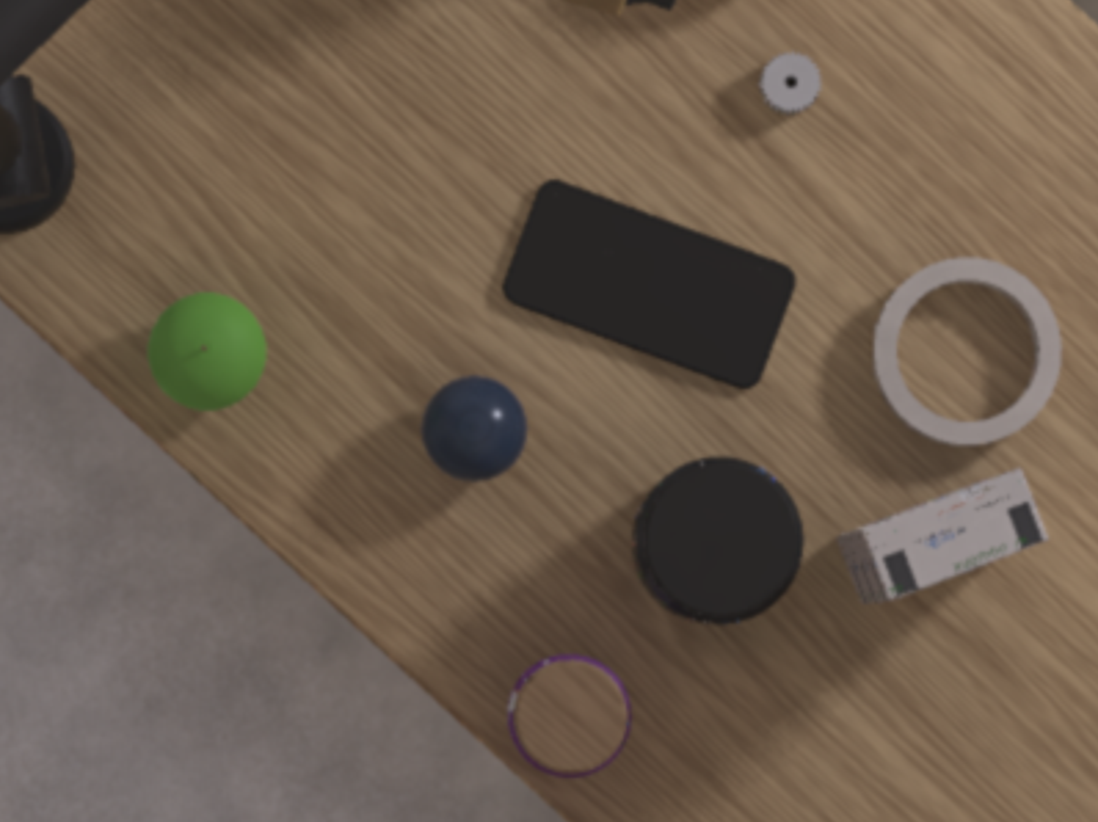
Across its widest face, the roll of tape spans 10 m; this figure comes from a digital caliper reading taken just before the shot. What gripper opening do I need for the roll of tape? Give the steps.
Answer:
10 m can't be right, so I'll go by the picture.
Distance ≈ 283.1 cm
Edge pixels: (881, 394), (1049, 310)
Apparent size = √((1049 - 881)² + (394 - 310)²) = 188 px
Focal length ≈ 5330 px
Physical size = distance · apparent size / focal length = 283.1 · 188 / 5330 = 10.0 cm
